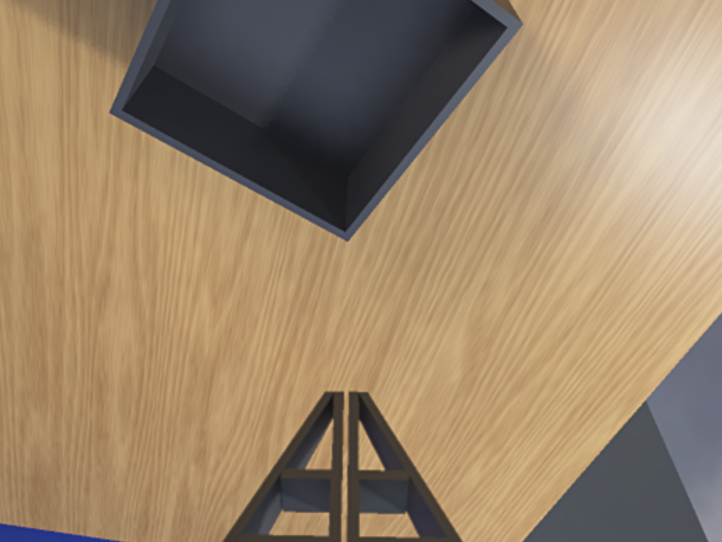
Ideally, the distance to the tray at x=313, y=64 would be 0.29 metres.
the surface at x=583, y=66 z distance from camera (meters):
0.247
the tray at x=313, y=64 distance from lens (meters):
0.244
